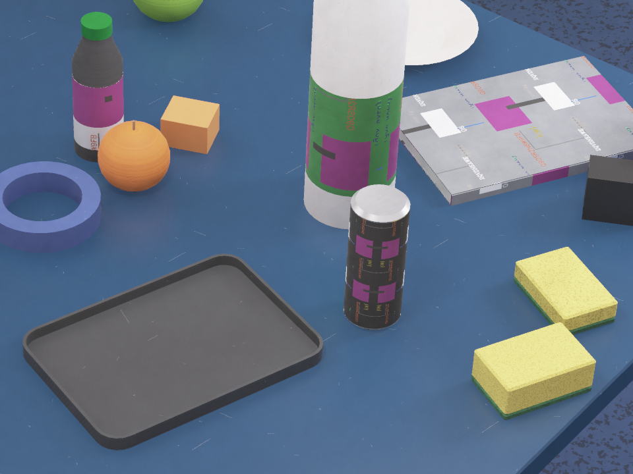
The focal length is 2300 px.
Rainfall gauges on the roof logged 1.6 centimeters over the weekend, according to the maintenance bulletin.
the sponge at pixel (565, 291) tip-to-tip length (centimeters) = 9
